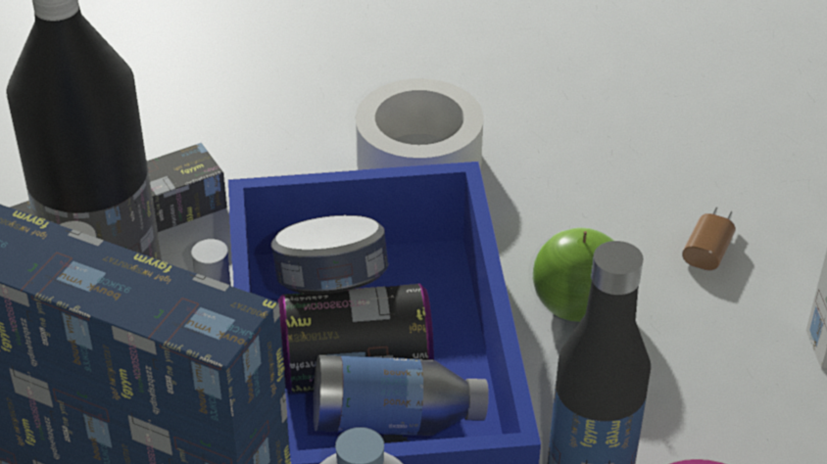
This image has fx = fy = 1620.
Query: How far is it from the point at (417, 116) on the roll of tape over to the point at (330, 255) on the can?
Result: 11.6 in
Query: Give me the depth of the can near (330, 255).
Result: 46.1 in
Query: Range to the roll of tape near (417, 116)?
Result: 55.9 in
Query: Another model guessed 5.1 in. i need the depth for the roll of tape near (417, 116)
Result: 55.9 in
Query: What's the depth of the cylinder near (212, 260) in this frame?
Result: 49.8 in
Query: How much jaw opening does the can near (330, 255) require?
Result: 3.2 in
